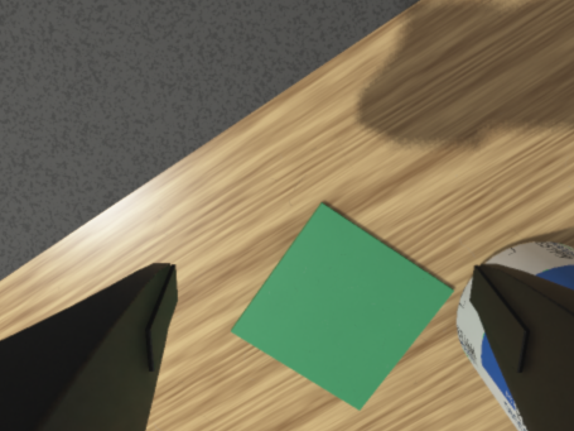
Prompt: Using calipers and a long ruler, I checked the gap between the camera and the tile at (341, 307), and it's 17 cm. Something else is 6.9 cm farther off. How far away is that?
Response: 23.9 cm

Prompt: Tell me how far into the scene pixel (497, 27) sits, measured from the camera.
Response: 15.1 cm

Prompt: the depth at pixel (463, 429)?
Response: 18.6 cm

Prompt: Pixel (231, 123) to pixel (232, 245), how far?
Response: 3.9 cm

